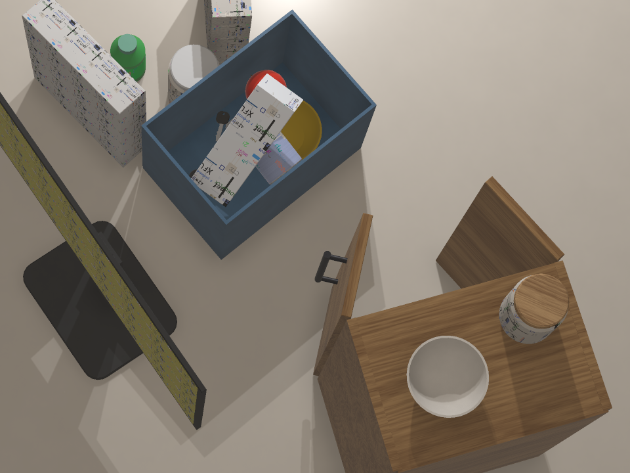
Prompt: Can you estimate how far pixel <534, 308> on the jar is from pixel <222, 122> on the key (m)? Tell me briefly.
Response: About 0.73 metres, straight-line.

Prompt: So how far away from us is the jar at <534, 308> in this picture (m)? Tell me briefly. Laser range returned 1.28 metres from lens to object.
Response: The stated value is 1.28 metres.

